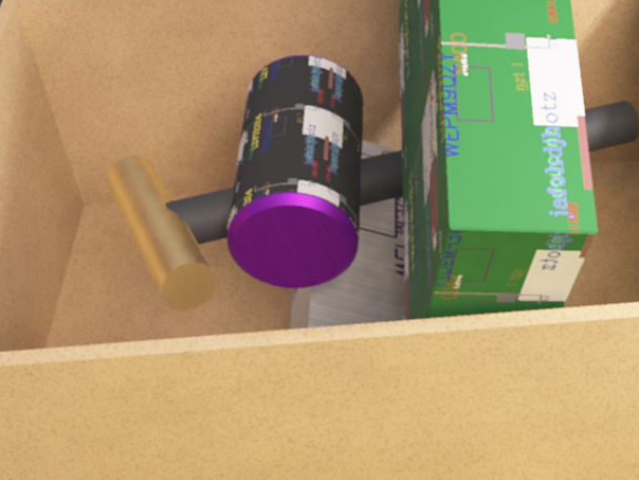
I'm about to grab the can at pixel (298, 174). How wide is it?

6.3 cm

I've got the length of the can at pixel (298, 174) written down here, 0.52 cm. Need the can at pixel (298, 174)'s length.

About 13.1 cm, going by the photo. Is 0.52 cm a typo?

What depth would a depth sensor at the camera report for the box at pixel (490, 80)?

57.6 cm

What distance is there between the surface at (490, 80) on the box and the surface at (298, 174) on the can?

14.1 cm

